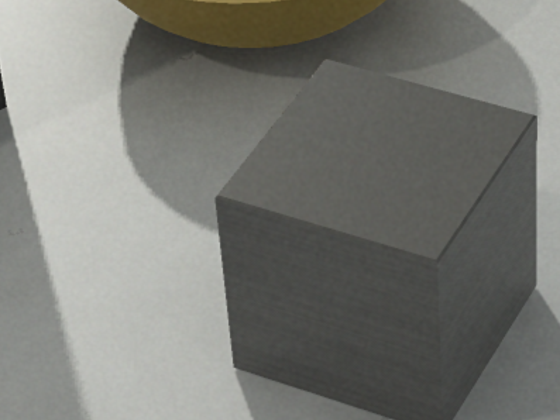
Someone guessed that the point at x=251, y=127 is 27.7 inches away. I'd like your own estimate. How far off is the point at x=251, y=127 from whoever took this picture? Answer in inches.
24.2 inches
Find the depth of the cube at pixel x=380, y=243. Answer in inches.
19.7 inches
